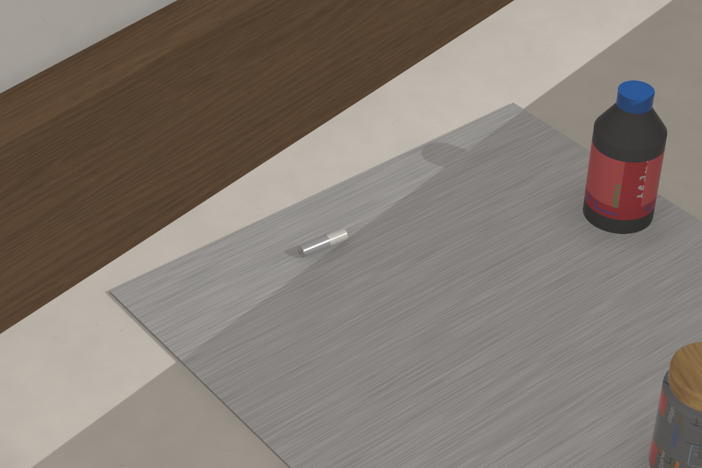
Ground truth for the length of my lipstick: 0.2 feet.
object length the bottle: 0.4 feet
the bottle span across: 0.2 feet
